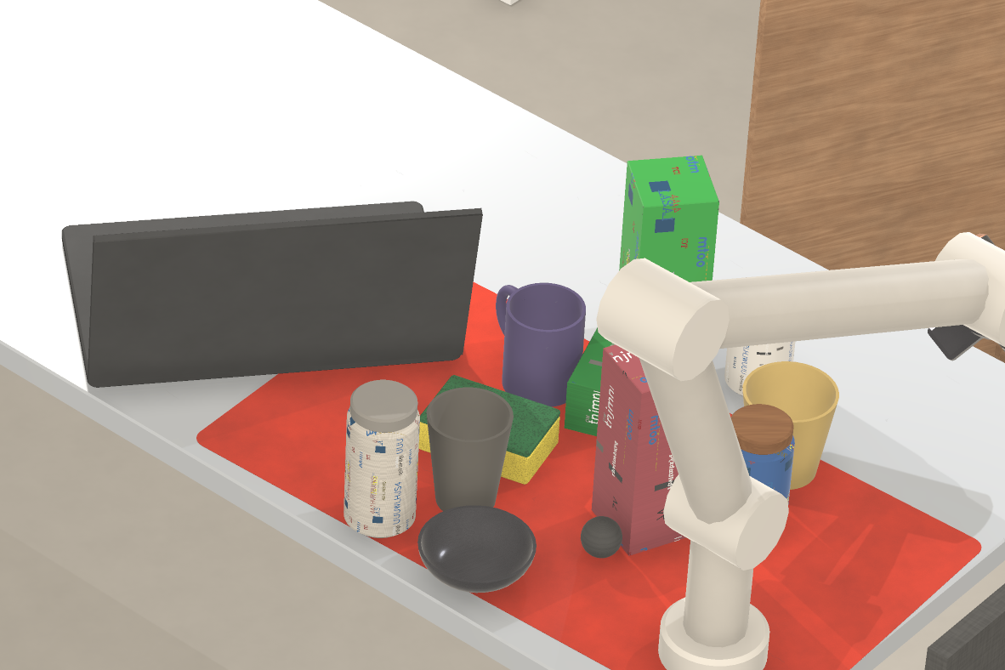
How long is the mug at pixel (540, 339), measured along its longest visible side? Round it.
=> 11 cm
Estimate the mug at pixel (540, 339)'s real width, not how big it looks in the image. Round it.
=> 7 cm
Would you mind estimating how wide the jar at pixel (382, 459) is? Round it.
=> 6 cm
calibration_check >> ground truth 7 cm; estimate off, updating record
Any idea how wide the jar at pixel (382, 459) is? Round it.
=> 7 cm
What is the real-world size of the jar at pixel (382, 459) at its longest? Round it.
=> 16 cm
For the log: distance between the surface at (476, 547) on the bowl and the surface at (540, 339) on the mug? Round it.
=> 25 cm
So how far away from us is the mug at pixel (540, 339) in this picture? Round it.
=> 500 cm
